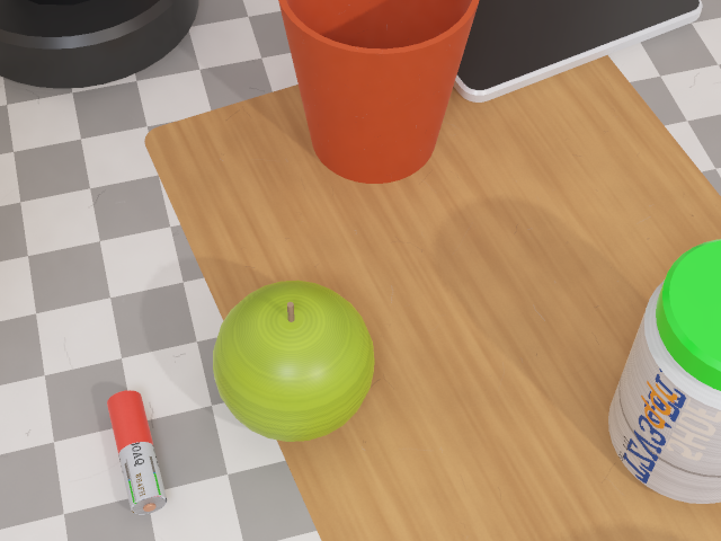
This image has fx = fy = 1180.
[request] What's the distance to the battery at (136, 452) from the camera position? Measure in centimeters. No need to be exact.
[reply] 47 centimeters
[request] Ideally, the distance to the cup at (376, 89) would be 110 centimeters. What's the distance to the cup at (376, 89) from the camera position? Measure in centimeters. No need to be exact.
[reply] 50 centimeters
